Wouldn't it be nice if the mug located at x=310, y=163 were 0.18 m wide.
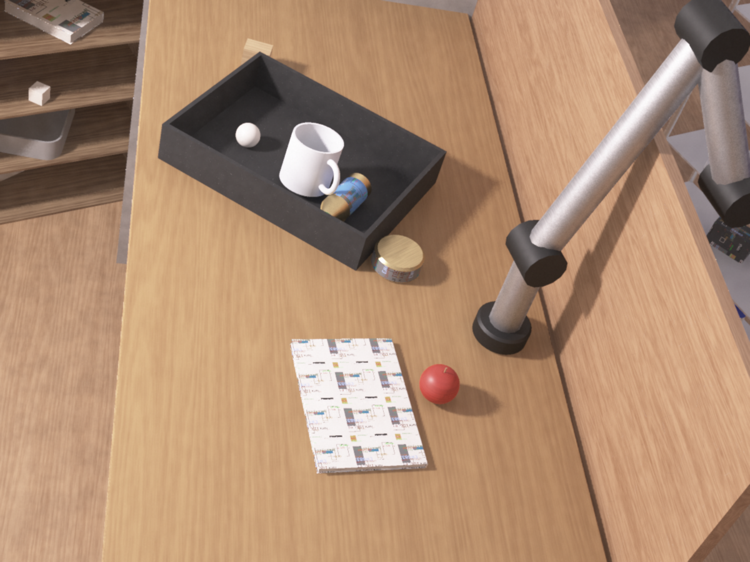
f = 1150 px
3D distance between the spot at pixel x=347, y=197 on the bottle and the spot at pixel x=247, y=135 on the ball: 0.22 m
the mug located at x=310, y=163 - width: 0.1 m
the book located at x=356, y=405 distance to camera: 1.68 m
